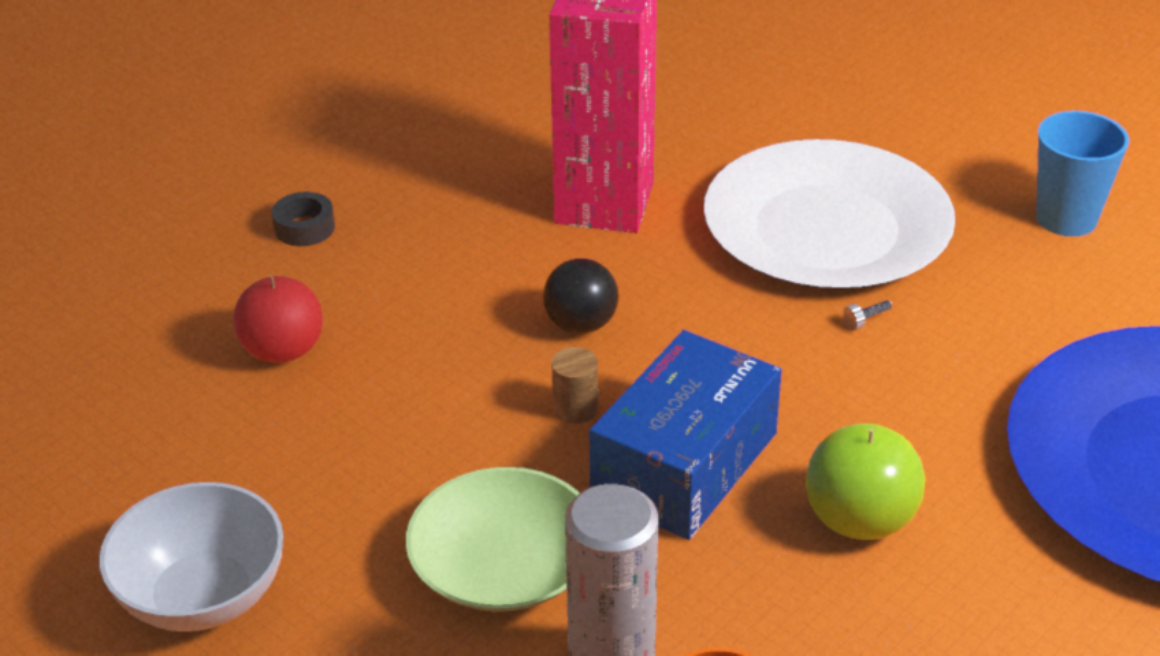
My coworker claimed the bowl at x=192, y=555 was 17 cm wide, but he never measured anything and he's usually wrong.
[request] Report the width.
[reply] 11.2 cm
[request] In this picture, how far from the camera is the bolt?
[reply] 132.4 cm
